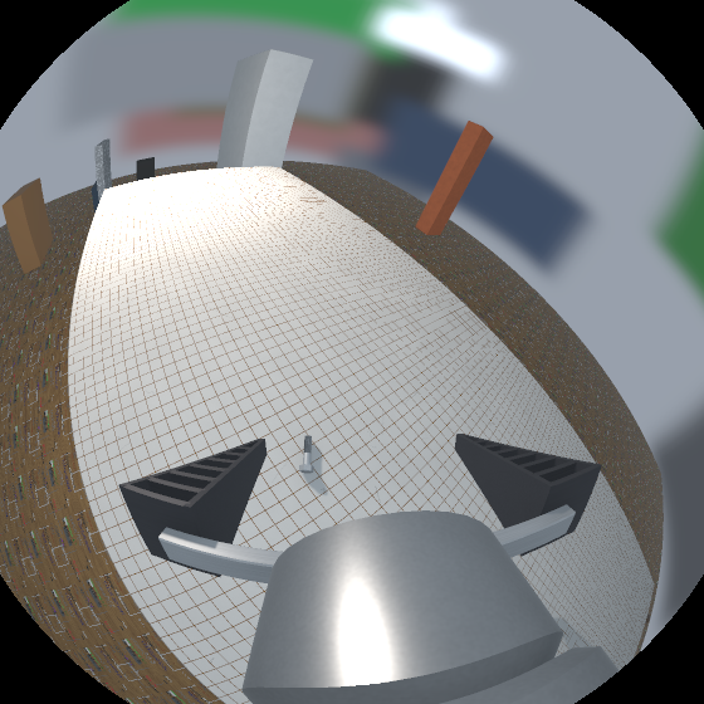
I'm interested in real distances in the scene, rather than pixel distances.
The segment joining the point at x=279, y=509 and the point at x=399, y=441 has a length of 116 millimetres.
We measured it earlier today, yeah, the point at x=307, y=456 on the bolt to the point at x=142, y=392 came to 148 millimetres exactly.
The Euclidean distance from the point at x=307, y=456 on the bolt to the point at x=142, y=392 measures 148 millimetres.
